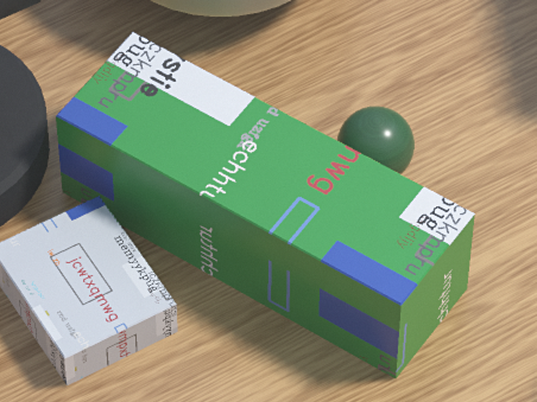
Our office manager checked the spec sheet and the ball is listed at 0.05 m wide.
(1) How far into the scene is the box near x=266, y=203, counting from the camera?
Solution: 1.99 m
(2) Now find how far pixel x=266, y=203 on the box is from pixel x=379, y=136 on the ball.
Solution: 0.12 m
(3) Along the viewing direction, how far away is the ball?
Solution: 2.07 m
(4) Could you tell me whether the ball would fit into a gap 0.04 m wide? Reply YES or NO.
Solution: NO
